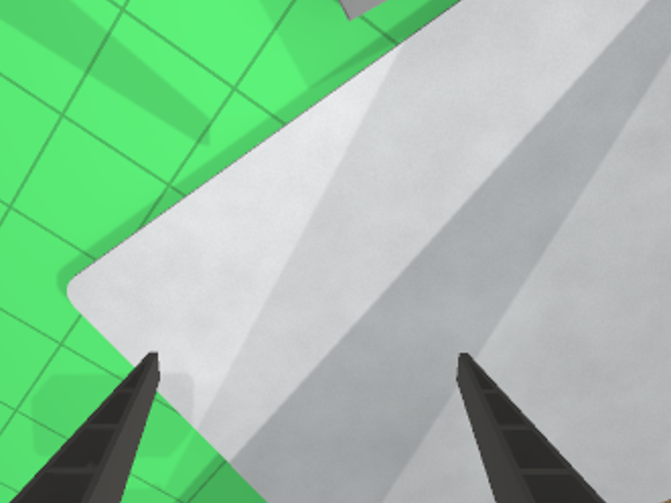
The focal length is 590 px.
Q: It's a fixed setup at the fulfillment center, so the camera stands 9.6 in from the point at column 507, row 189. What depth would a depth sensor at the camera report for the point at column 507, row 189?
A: The answer is 9.6 in.
